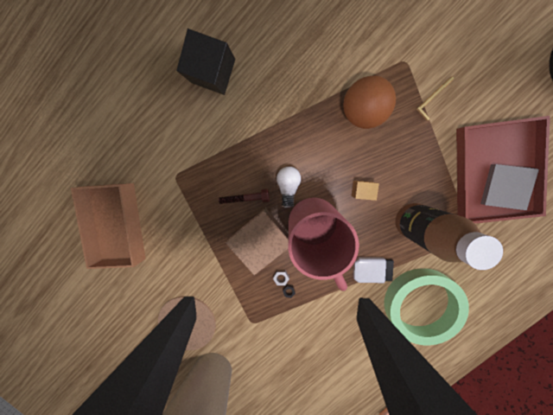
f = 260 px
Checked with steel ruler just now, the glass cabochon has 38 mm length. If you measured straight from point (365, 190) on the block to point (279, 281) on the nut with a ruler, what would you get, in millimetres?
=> Approximately 170 mm
